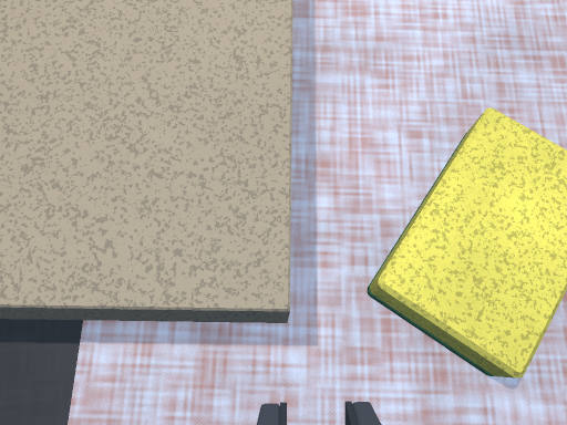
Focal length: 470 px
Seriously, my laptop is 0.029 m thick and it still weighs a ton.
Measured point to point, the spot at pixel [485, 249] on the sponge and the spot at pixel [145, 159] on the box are 0.135 m apart.
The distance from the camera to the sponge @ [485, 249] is 0.184 m.
